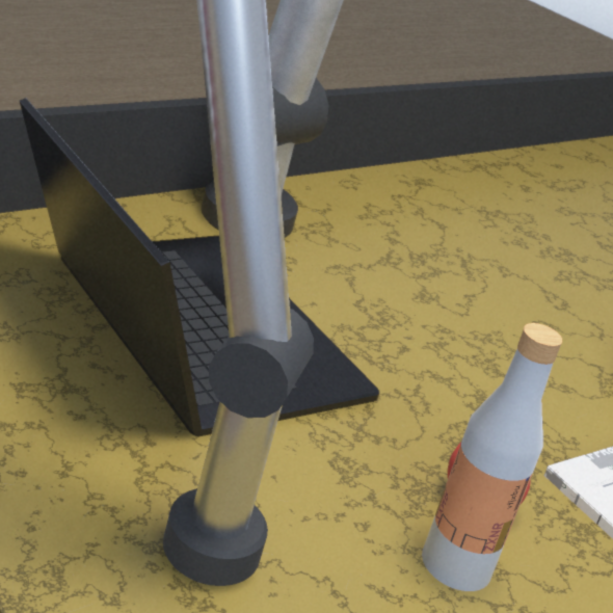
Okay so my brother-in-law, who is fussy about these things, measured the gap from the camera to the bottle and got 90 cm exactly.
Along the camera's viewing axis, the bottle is 90 cm out.
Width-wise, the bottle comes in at 5.8 cm.
